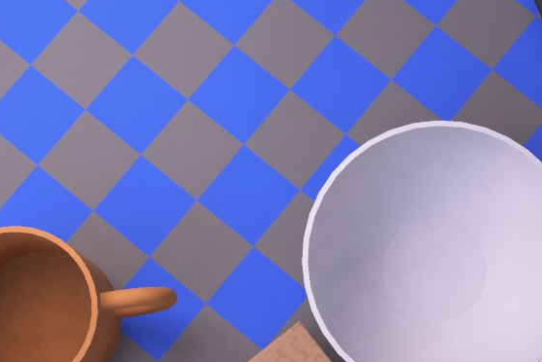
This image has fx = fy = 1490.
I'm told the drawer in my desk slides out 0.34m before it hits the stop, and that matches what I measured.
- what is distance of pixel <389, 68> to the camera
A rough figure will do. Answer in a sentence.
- Pixel <389, 68> is at a depth of 0.87m.
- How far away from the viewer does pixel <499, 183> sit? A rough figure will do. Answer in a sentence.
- The distance between the lens and pixel <499, 183> is 0.83m.
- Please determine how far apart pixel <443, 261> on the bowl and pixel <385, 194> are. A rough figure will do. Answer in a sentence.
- As the crow flies, pixel <443, 261> on the bowl to pixel <385, 194> is 0.05m.
